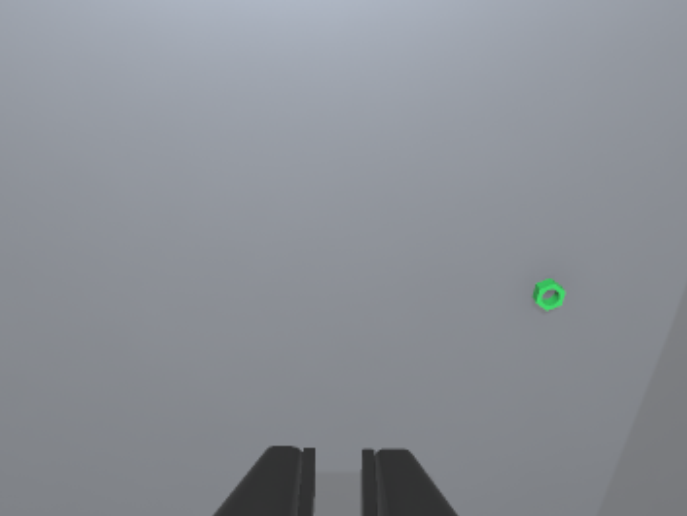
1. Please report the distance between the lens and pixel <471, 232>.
Close to 245 millimetres.
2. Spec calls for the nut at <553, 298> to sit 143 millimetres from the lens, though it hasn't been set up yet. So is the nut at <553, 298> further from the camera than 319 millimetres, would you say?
No.
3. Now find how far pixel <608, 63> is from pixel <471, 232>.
69 millimetres or so.
